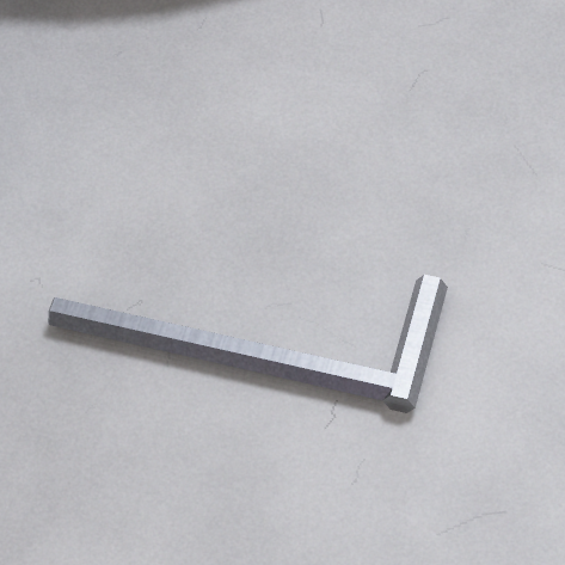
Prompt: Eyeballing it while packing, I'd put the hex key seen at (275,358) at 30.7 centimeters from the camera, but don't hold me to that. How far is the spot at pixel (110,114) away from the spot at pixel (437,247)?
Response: Estimated: 7.3 centimeters.

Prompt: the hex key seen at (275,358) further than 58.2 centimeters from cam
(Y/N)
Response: N

